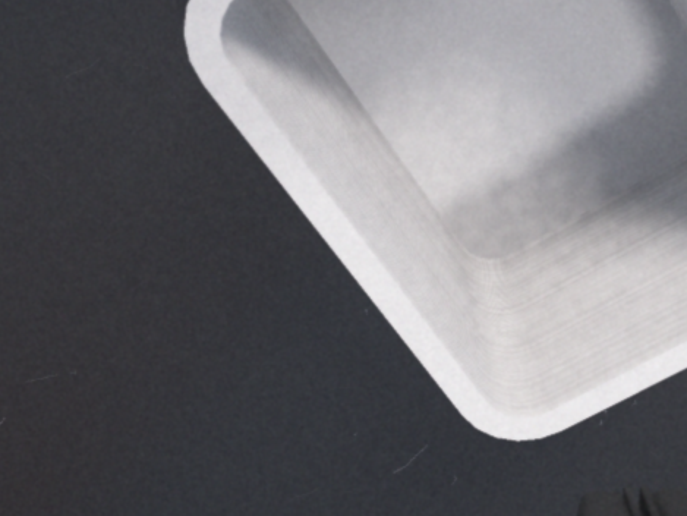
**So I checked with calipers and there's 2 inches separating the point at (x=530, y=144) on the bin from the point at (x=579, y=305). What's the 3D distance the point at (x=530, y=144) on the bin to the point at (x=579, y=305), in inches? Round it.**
2

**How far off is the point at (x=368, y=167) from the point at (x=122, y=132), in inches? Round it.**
3

